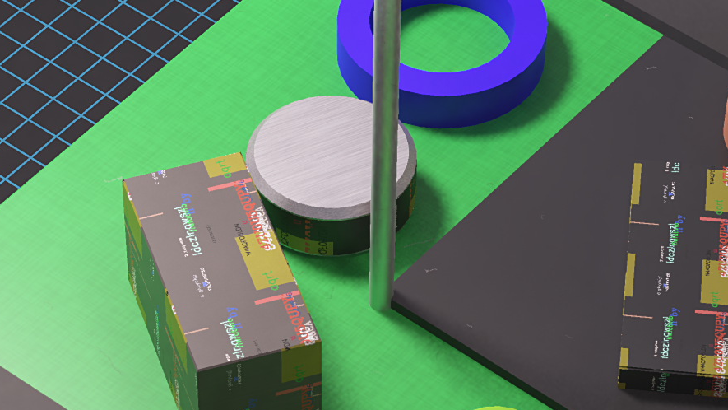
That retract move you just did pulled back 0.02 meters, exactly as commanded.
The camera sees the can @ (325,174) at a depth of 1.61 meters.
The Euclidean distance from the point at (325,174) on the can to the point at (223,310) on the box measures 0.14 meters.
